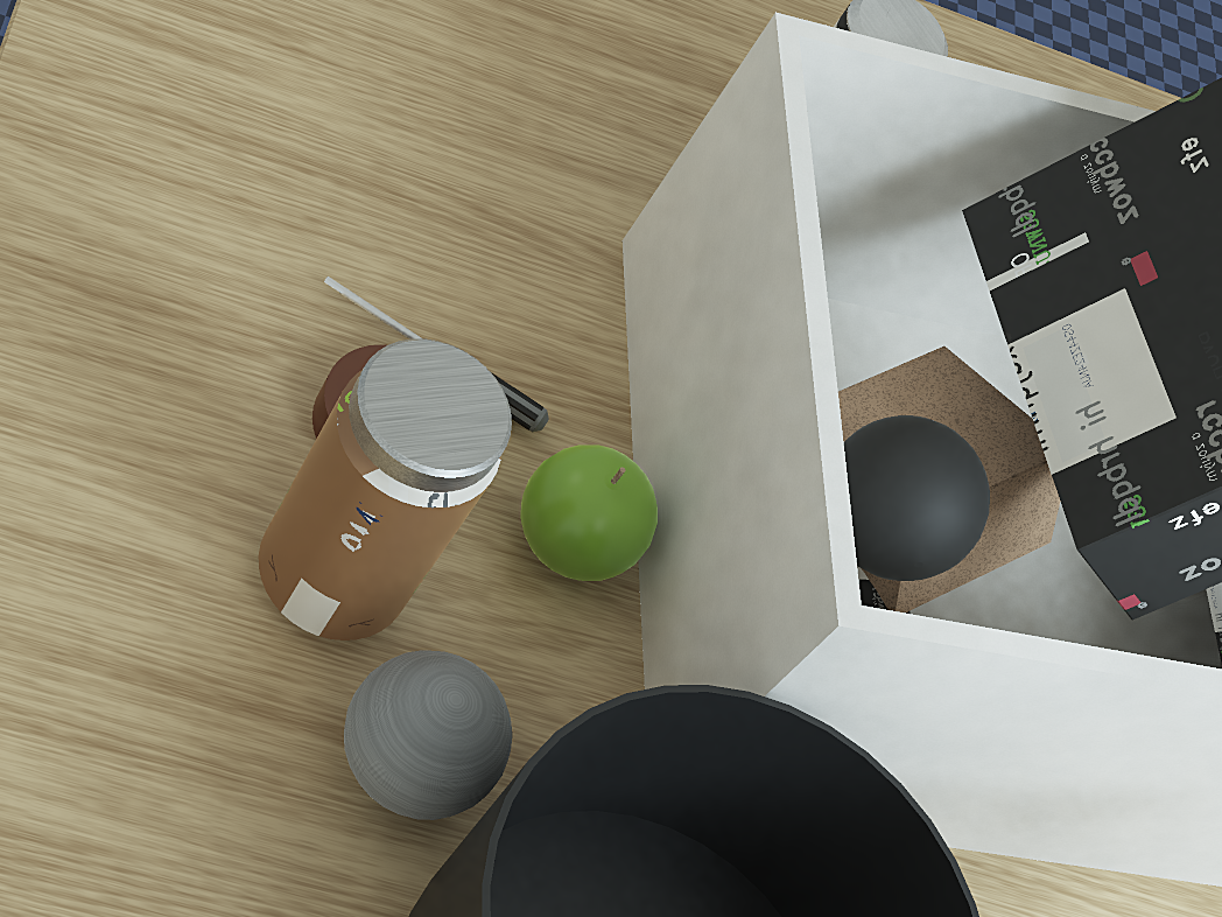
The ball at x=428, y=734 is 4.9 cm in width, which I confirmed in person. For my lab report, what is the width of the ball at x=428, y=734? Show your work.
Actual size = 4.9 cm (as stated)
There's nothing to calculate: the width is 4.9 cm.
